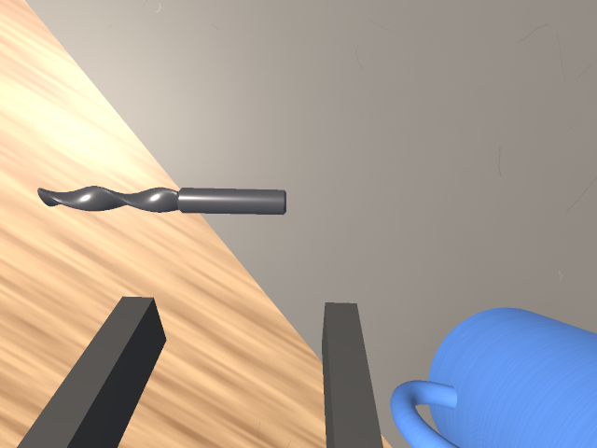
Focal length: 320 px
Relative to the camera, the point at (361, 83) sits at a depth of 17.1 centimeters.
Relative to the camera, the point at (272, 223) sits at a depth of 16.8 centimeters.
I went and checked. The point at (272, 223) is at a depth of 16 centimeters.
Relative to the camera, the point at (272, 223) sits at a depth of 16 centimeters.
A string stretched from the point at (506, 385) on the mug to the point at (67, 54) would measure 24.3 centimeters.
